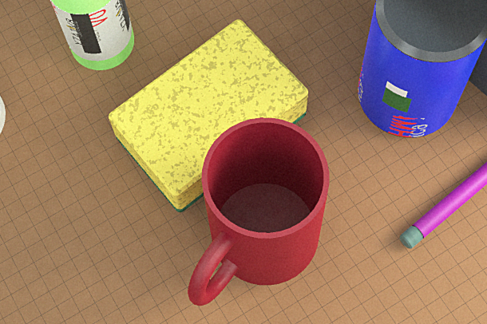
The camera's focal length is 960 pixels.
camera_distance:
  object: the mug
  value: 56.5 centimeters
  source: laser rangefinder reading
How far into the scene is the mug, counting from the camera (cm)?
56.5 cm.
